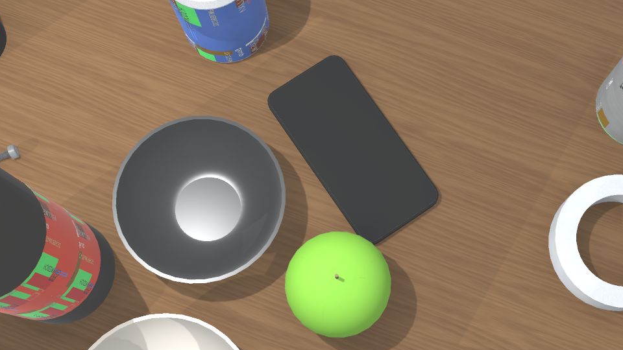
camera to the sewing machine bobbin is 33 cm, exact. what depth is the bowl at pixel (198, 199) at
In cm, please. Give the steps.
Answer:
Actual size ≈ 13.6 cm
Edges: (112, 199), (285, 199)
Size in the image = 285 - 112 = 173 px
Focal length ≈ 830 px
Depth = focal length * actual size / size in the image = 830 * 13.6 / 173 = 65.2 cm
